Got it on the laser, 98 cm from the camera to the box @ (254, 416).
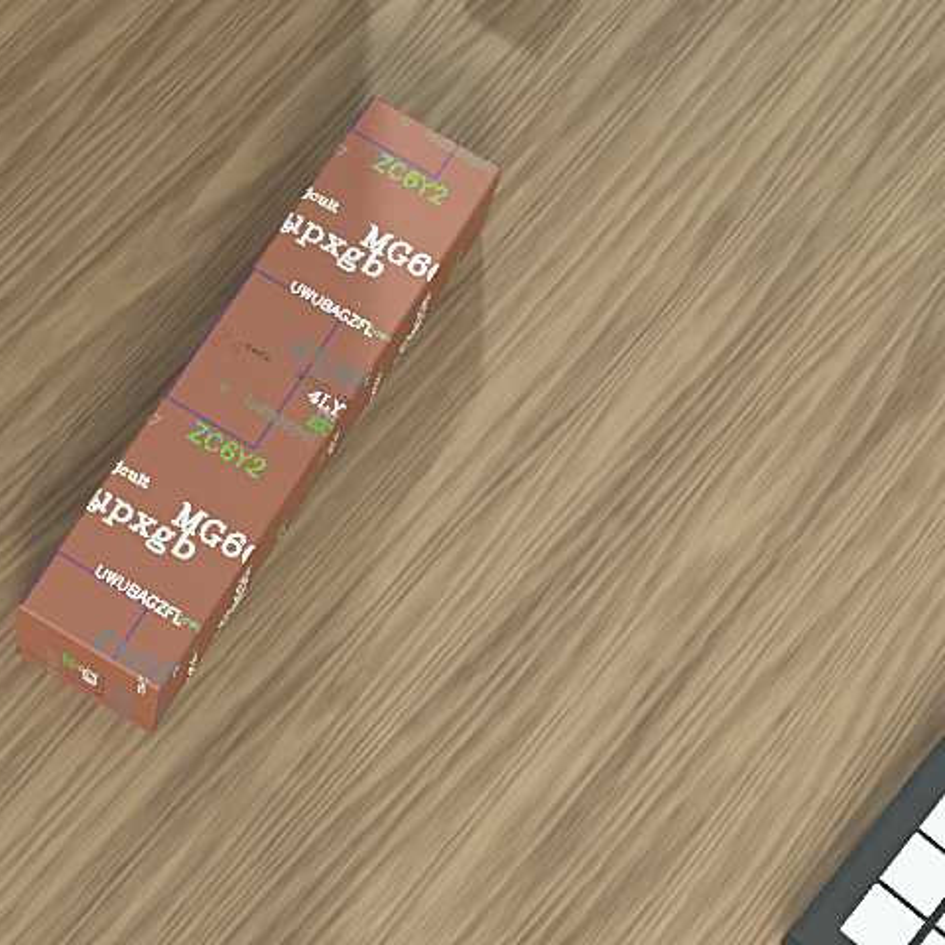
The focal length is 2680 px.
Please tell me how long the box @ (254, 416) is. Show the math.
Distance ≈ 98.0 cm (your figure)
Edges: (74, 686), (436, 132)
Span in pixels = √((436 − 74)² + (686 − 132)²) = 662 px
Actual span = distance × span in pixels / focal length = 98.0 × 662 / 2680 = 24.2 cm
